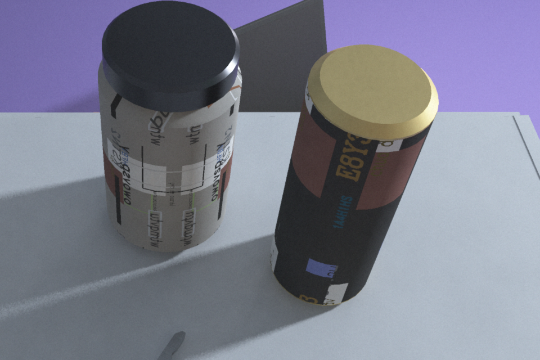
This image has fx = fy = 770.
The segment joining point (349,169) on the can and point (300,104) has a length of 0.971 m.
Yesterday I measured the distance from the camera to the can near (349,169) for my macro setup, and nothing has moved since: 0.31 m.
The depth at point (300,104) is 1.287 m.
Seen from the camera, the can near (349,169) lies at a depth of 0.31 m.
